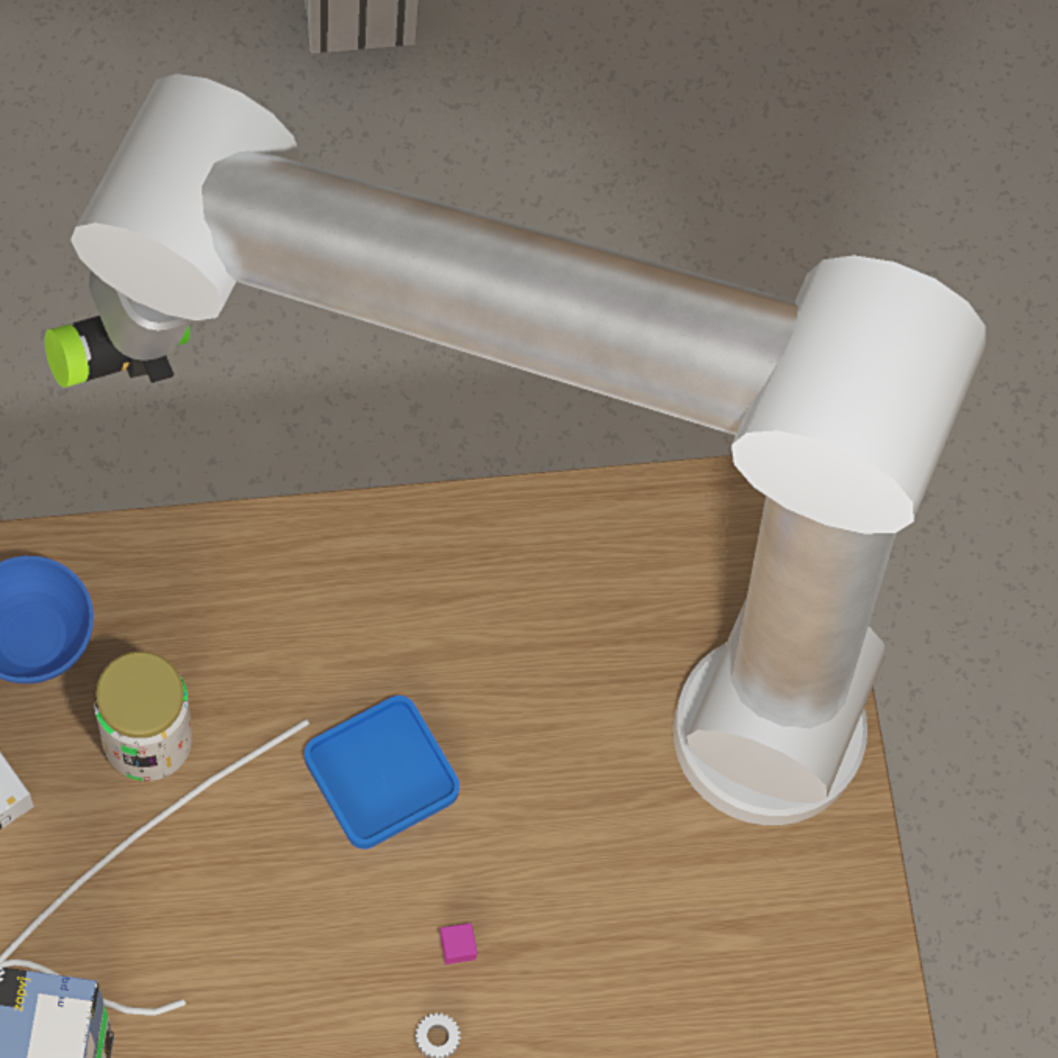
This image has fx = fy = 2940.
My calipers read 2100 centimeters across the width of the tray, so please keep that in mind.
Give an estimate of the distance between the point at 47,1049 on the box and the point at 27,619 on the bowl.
approximately 42 centimeters
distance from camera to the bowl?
approximately 229 centimeters
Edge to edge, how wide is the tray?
2100 centimeters can't be right. It looks like about 9 centimeters.
